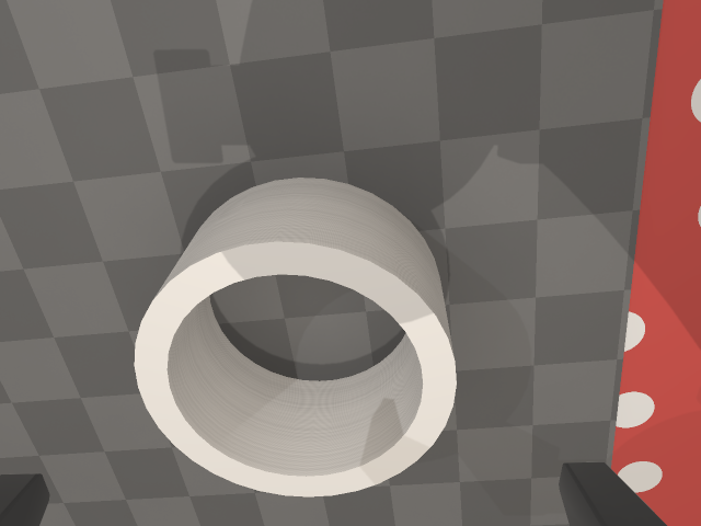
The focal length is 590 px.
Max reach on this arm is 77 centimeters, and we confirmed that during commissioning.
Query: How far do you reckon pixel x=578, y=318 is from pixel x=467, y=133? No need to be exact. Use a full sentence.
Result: A straight line from pixel x=578, y=318 to pixel x=467, y=133 would be 8 centimeters long.
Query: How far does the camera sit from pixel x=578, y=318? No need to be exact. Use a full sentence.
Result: Relative to the camera, pixel x=578, y=318 sits at a depth of 21 centimeters.
